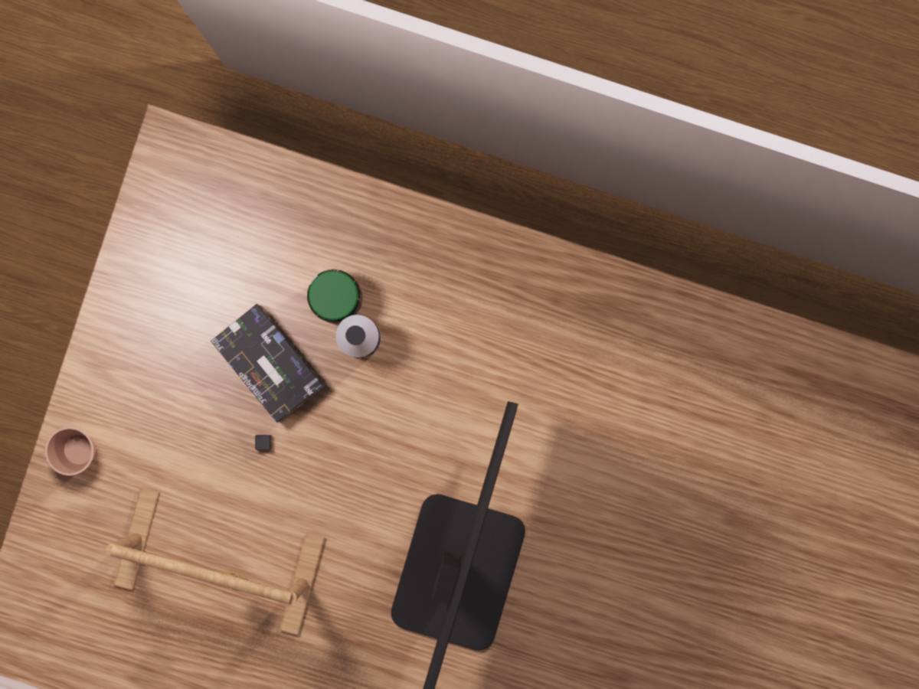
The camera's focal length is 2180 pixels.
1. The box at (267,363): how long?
0.16 metres
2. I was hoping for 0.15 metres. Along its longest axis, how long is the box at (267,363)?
0.16 metres
